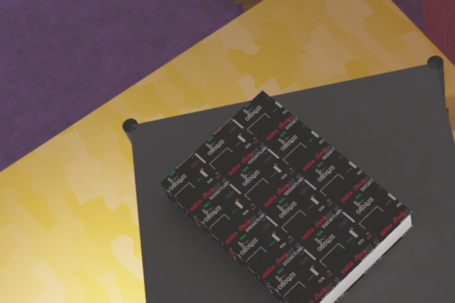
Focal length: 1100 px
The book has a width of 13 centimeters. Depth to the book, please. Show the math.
Real size ≈ 13.0 cm (your figure)
Endpoints: (235, 260), (336, 151)
Size in the image = √((336 − 235)² + (260 − 151)²) = 149 px
Depth = focal length × real size / size in the image = 1100 × 13.0 / 149 = 96.0 cm
